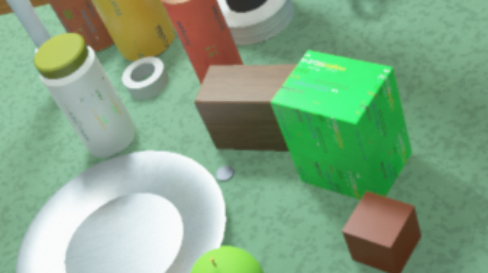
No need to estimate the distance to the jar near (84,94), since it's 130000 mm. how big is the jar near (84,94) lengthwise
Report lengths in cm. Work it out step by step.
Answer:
130000 mm can't be right, so I'll go by the picture.
Distance ≈ 83.6 cm
Edge pixels: (49, 39), (123, 150)
Size in pixels = √((123 − 49)² + (150 − 39)²) = 133 px
Focal length ≈ 810 px
Physical size = distance × size in pixels ÷ focal length = 83.6 × 133 ÷ 810 = 13.7 cm
